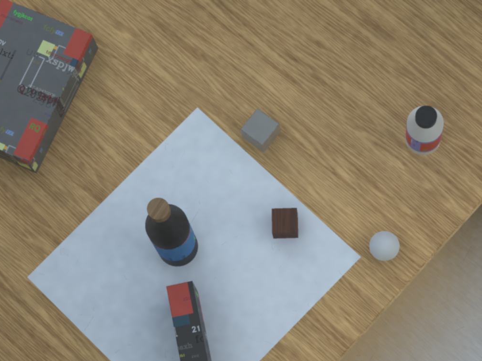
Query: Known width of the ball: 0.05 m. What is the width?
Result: 0.05 m
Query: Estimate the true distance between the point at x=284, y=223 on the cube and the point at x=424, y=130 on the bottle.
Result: Approximately 0.28 m
